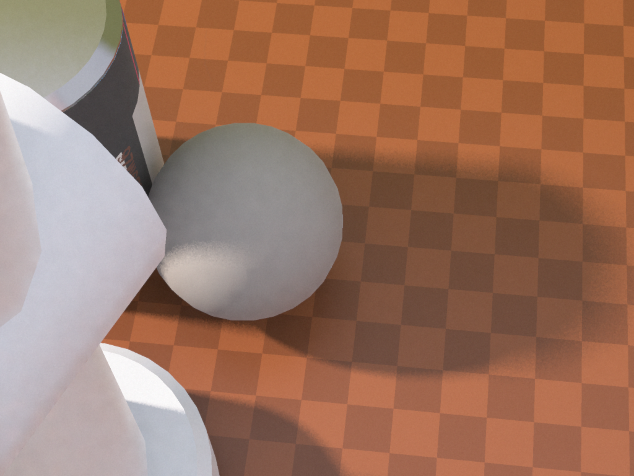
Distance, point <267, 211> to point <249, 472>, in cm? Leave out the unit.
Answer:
9
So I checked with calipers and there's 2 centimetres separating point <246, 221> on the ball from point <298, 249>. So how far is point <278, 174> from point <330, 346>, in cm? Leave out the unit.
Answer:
7
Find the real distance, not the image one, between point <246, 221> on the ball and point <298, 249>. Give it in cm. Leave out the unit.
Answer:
2
